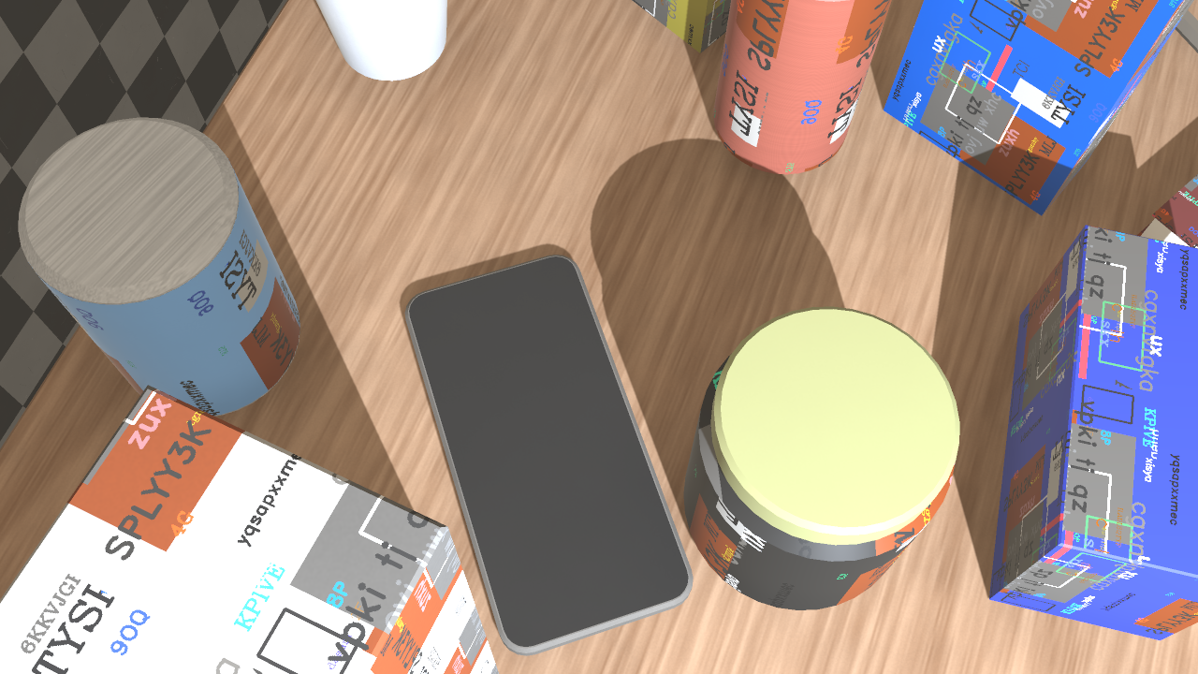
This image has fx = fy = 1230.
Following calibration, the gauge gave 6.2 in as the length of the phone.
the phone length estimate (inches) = 6.2
